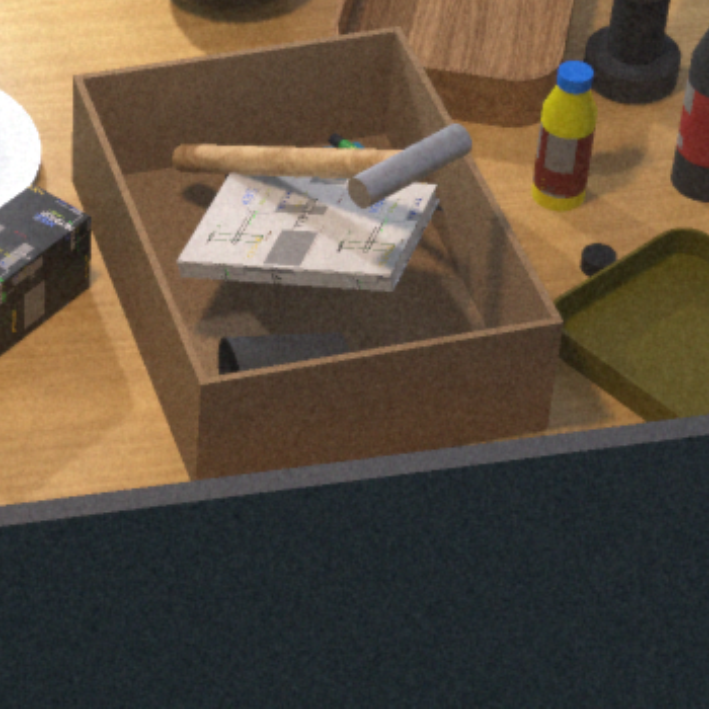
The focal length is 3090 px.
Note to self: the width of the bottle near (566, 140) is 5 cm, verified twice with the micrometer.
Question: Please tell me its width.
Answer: 5 cm

